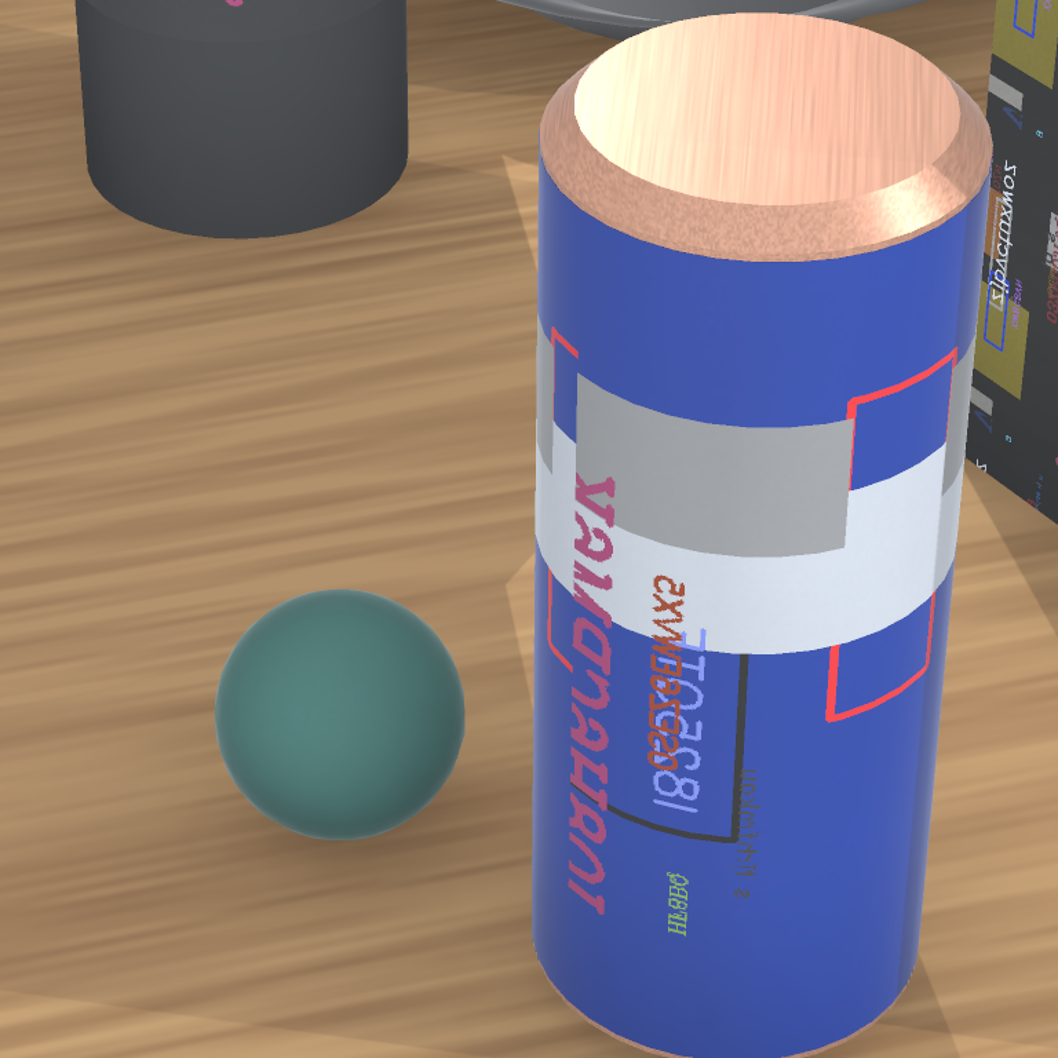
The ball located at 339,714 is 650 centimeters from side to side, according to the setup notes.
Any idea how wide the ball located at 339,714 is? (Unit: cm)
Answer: About 3.5 centimeters, going by the photo. Is 650 centimeters a typo?
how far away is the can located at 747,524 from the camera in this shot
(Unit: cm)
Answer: 43.5 centimeters
